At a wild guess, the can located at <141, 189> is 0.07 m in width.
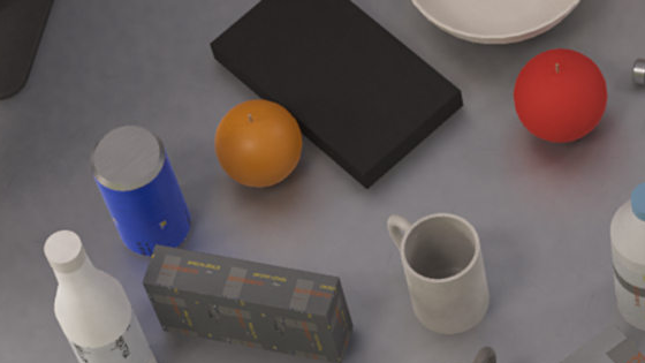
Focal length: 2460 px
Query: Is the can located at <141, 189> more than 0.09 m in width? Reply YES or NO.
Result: NO
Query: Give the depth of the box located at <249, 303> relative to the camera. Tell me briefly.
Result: About 2.08 m from the camera.
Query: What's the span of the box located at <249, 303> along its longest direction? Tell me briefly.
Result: Roughly 0.18 m.
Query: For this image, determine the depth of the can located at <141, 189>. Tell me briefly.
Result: Approximately 2.11 m.
